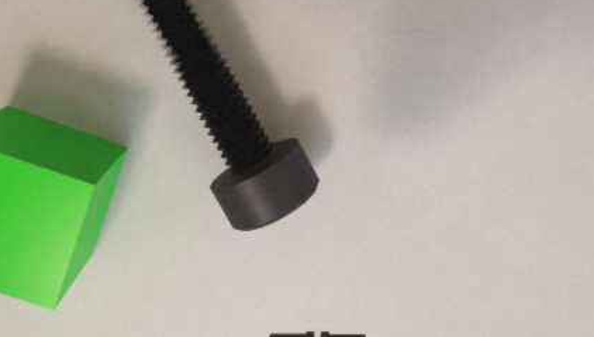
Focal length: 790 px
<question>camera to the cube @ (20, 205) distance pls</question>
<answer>167 mm</answer>
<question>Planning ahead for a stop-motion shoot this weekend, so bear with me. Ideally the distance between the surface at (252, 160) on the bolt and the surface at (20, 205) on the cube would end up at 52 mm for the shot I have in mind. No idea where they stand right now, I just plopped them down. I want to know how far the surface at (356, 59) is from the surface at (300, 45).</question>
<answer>14 mm</answer>
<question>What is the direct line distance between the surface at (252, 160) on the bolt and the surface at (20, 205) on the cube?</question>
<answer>49 mm</answer>
